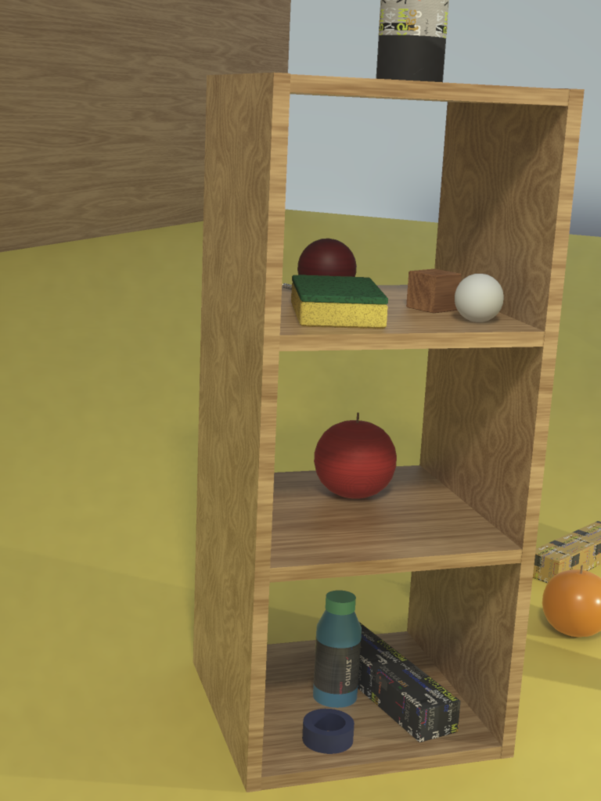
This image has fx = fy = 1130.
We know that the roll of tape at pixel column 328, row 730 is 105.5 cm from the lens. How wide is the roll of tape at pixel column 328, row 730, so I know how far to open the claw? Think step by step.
Depth = 105.5 cm (from the question)
Edges: (303, 729), (353, 732)
Span in the image = sqrt((353 - 303)^2 + (732 - 729)^2) = 50 px
Physical span = depth * span in the image / focal length = 105.5 * 50 / 1130 = 4.7 cm
